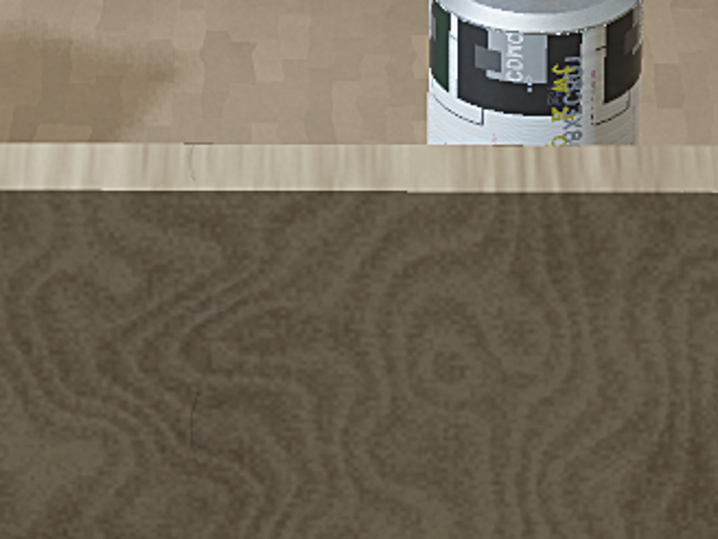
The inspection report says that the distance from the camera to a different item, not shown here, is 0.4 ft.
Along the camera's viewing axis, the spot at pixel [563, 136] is 6.4 ft out.
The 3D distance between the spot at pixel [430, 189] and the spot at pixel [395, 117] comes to 3.8 ft.
